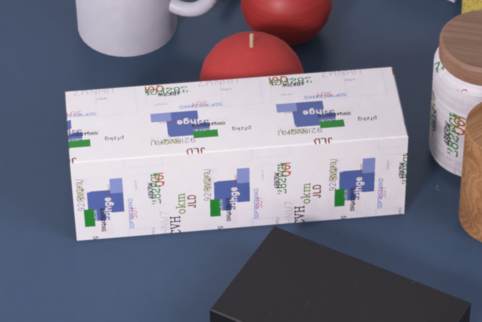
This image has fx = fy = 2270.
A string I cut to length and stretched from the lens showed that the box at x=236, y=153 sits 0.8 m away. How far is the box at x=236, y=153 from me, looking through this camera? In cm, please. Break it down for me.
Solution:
Distance = 80.0 cm (as stated)
There's nothing to calculate: the depth is 80.0 cm.
